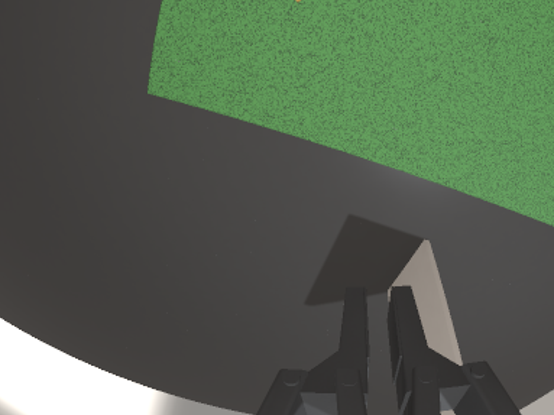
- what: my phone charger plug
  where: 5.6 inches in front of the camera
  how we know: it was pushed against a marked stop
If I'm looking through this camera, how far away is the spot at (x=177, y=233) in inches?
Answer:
74.2 inches.
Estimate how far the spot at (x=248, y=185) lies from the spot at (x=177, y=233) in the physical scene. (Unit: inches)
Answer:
22.7 inches.
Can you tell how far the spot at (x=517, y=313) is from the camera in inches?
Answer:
78.7 inches.
